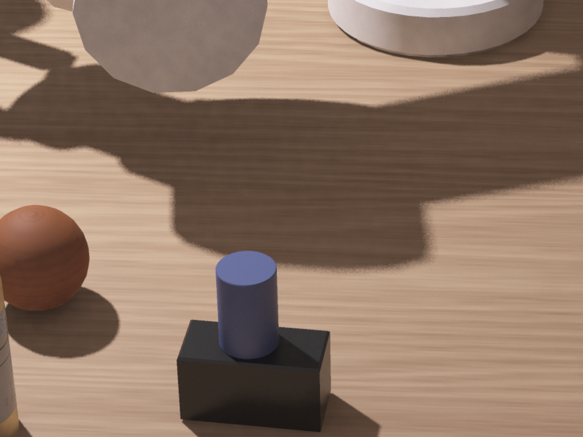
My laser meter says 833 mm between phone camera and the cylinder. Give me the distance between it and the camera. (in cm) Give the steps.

Distance from the camera: about 83.3 cm (given)
No estimate is needed, so the answer is 83.3 cm.
